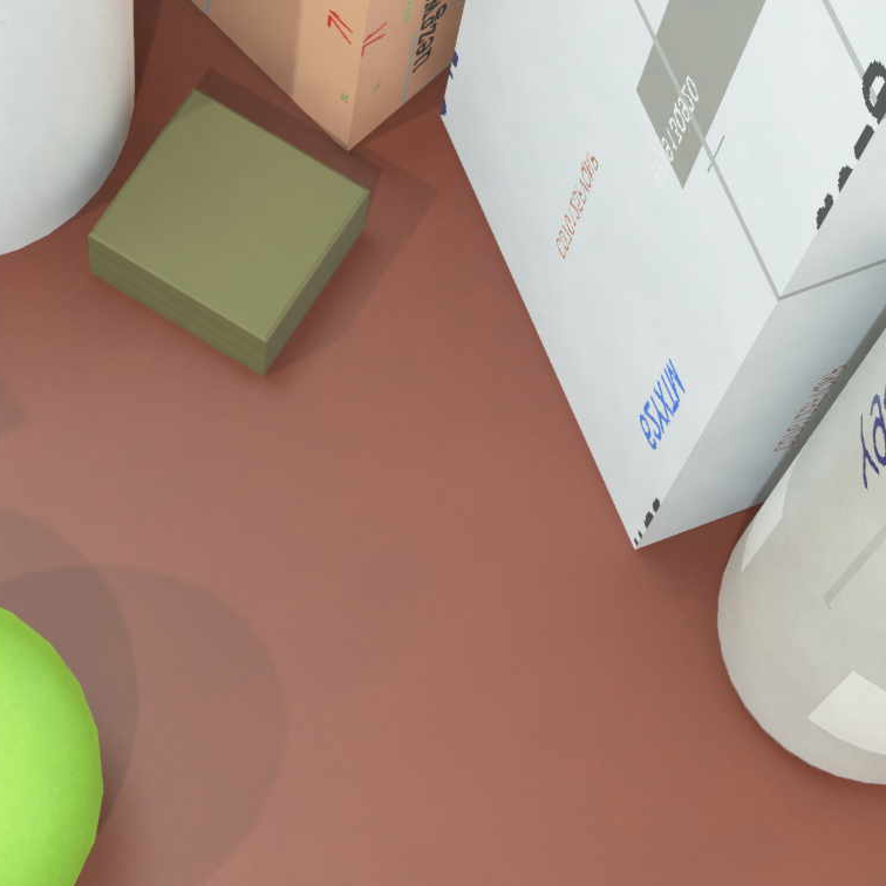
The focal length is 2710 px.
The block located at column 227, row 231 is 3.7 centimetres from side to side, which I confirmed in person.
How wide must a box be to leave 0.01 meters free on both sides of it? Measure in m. 0.057 meters
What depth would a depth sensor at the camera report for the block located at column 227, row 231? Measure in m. 0.449 meters
